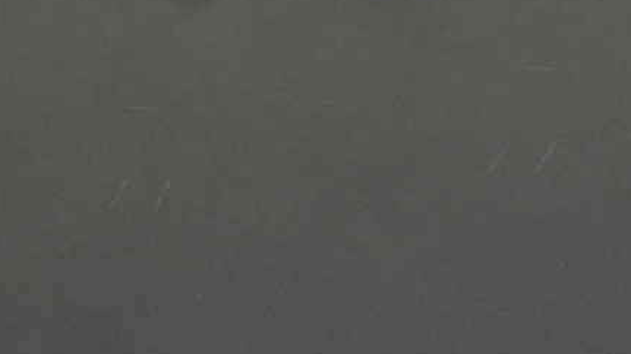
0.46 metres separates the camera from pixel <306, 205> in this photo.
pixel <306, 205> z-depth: 0.46 metres
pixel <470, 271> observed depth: 0.47 metres
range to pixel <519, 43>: 0.42 metres
